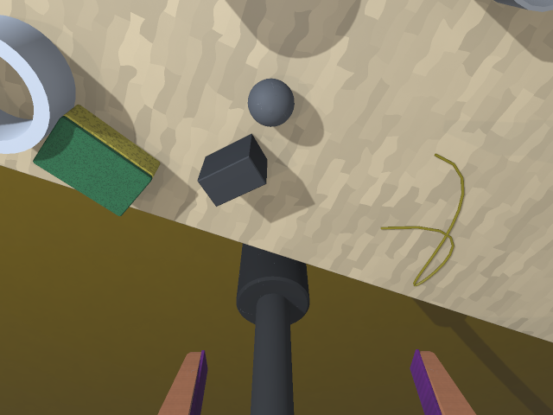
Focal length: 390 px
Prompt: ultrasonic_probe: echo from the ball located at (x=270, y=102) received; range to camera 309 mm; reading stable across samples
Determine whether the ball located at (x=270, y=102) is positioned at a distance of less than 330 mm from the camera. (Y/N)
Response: Y

